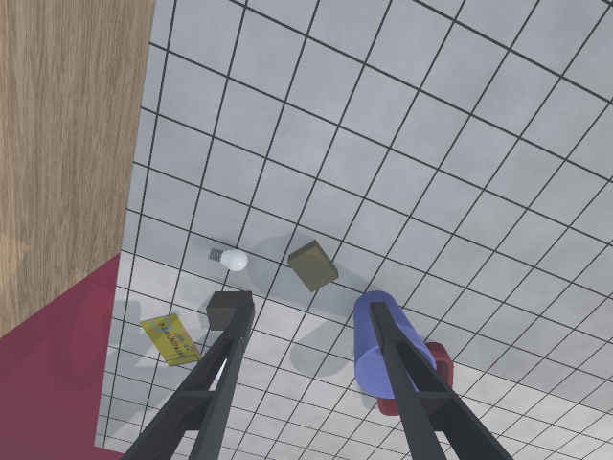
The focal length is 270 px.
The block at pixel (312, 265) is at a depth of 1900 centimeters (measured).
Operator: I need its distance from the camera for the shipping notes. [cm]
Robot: That 1900 centimeters doesn't fit this picture. I'd estimate 29.6 centimeters.
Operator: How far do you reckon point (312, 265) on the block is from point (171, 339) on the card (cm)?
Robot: 23.2 centimeters
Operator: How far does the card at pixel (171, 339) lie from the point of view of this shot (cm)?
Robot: 36.8 centimeters
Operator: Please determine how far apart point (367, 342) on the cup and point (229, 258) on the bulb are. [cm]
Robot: 16.5 centimeters
